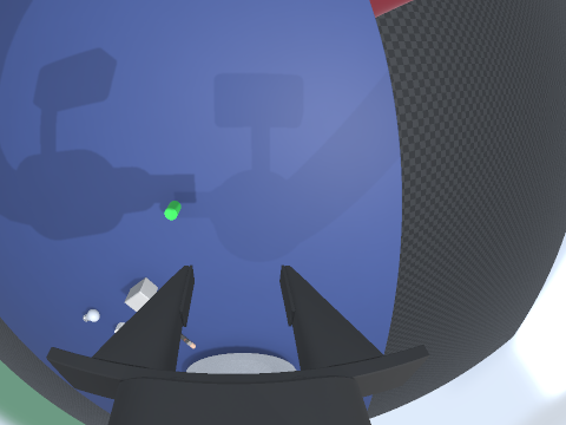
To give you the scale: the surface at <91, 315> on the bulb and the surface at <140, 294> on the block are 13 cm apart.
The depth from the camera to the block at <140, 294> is 25.2 cm.
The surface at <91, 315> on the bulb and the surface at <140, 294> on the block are 13 cm apart.
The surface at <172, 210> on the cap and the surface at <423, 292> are 185.9 cm apart.
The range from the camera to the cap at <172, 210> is 22.6 cm.
